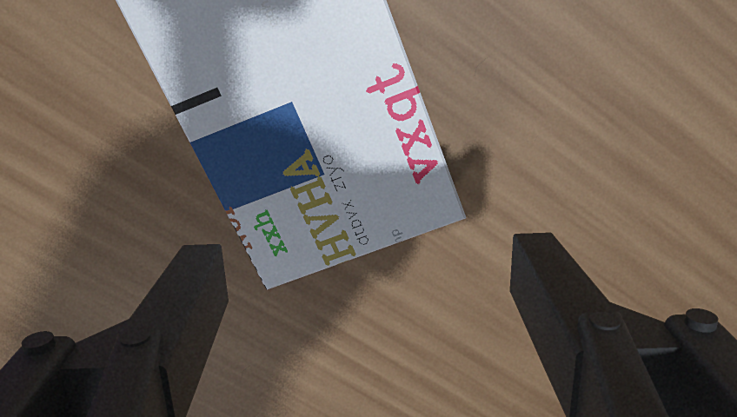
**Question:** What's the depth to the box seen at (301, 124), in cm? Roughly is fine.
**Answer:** ~20 cm

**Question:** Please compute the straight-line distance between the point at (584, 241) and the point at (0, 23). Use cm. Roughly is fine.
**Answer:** ~22 cm

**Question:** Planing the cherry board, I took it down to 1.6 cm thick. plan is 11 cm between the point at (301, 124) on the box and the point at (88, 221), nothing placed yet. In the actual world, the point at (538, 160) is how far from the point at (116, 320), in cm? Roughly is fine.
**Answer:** ~18 cm

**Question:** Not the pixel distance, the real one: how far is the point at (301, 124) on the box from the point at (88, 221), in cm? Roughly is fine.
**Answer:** ~10 cm

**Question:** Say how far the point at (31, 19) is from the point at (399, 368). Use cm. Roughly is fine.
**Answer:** ~19 cm

